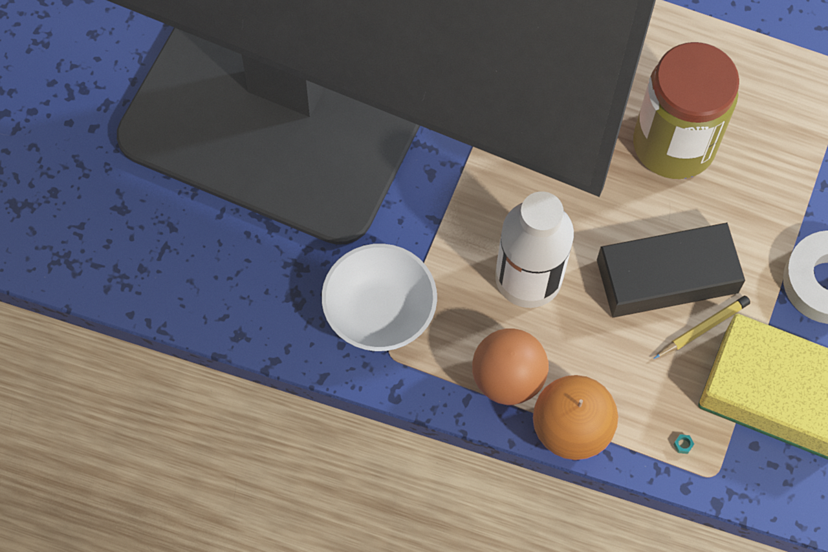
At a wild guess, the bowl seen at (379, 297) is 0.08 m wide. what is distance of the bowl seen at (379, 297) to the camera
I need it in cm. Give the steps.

Real size ≈ 8.6 cm
Edge pixels: (322, 297), (436, 297)
Size in pixels = 436 − 322 = 114 px
Focal length ≈ 1640 px
Distance = focal length × real size ÷ size in pixels = 1640 × 8.6 ÷ 114 = 123.7 cm
